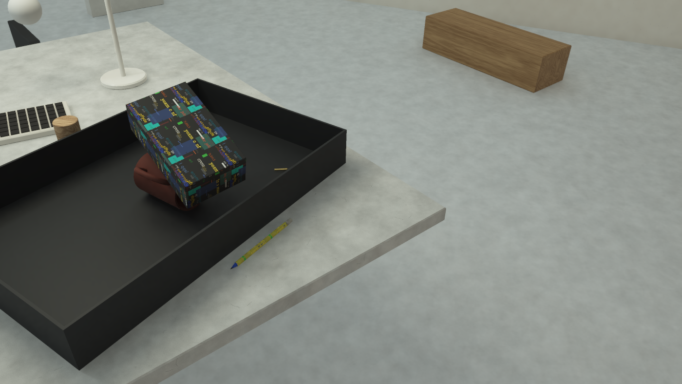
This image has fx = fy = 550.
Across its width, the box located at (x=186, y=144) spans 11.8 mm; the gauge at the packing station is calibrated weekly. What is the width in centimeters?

11.8 mm can't be right. It looks like about 11.8 cm.

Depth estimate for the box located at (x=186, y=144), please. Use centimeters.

87.4 cm.

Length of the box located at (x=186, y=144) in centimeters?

20 cm.

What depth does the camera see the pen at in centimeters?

88.6 cm.

